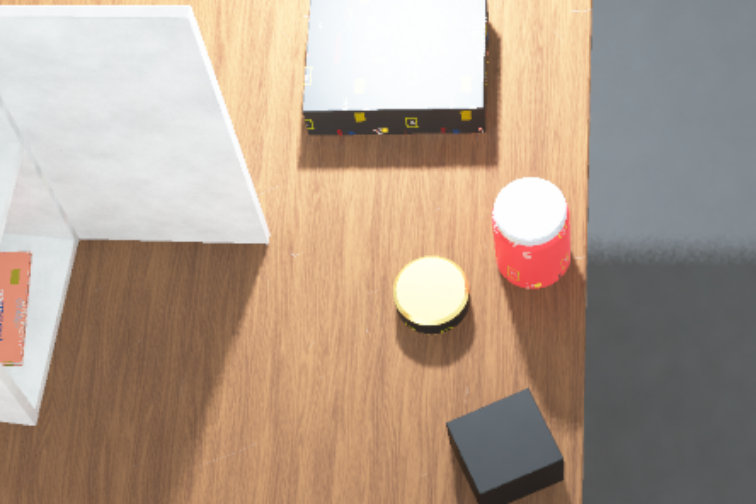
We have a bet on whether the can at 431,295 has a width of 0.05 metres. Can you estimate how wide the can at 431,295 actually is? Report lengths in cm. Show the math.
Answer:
Depth ≈ 220.4 cm
Endpoints: (394, 294), (469, 294)
Size in pixels = 469 - 394 = 75 px
Focal length ≈ 1970 px
True size = depth * size in pixels / focal length = 220.4 * 75 / 1970 = 8.4 cm
